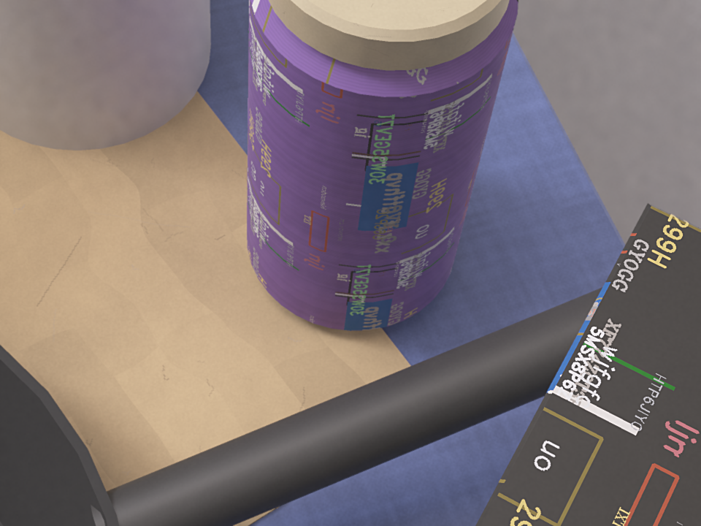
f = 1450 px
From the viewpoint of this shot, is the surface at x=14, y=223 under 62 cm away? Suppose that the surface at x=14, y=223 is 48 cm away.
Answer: yes
